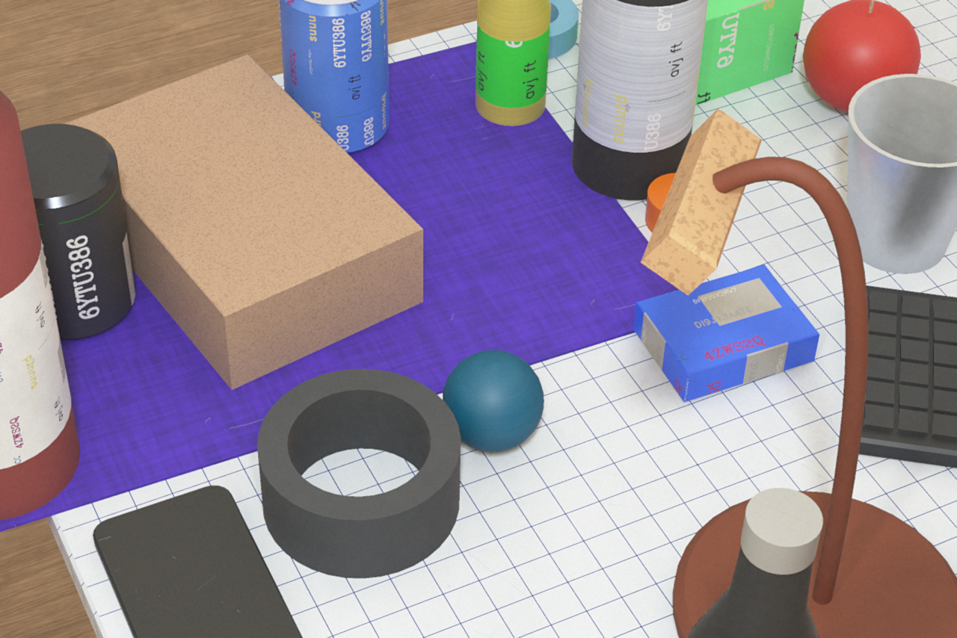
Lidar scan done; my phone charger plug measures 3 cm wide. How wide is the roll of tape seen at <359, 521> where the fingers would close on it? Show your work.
Distance from the camera ≈ 100.5 cm
Opposite edges: (259, 474), (460, 474)
Apparent size = 460 − 259 = 201 px
Focal length ≈ 1920 px
Actual size = distance from the camera × apparent size ÷ focal length = 100.5 × 201 ÷ 1920 = 10.5 cm
